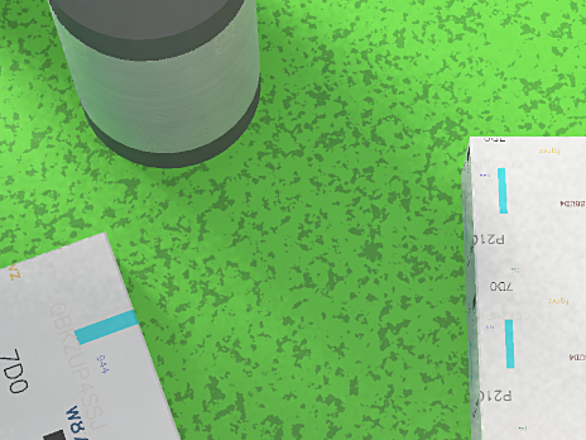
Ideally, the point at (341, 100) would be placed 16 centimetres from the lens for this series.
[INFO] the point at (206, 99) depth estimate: 55 centimetres.
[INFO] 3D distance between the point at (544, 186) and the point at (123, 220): 15 centimetres.
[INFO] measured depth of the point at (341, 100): 61 centimetres.
